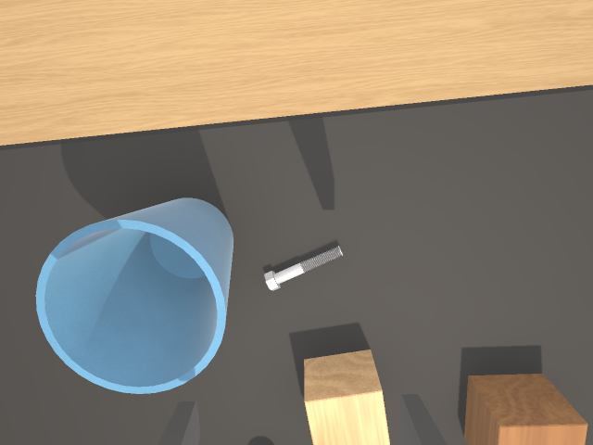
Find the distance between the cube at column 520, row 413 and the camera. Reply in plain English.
Close to 0.225 m.

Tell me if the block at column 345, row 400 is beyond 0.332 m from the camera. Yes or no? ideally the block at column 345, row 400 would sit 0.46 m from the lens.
no

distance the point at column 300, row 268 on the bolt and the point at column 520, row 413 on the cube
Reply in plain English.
They're about 0.134 m apart.

